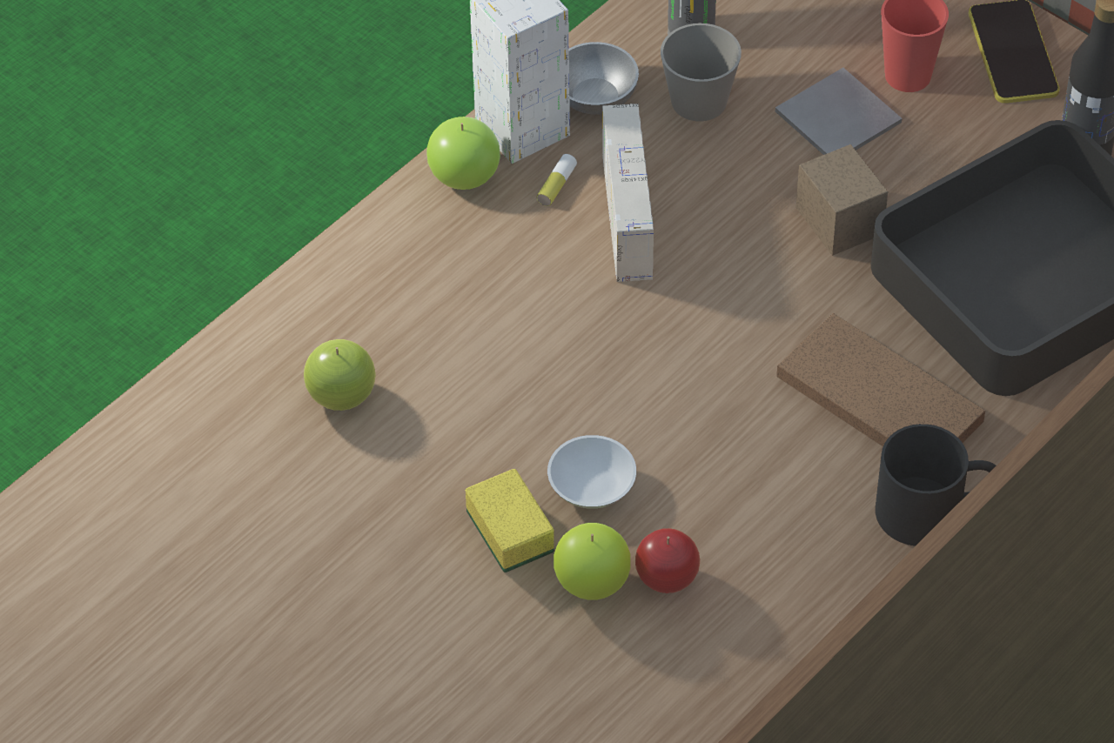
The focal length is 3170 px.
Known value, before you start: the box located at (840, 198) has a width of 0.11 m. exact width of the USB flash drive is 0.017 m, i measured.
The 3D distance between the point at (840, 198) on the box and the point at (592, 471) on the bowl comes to 0.5 m.
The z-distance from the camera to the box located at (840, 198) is 4.09 m.
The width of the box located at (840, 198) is 0.11 m.
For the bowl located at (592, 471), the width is 0.11 m.
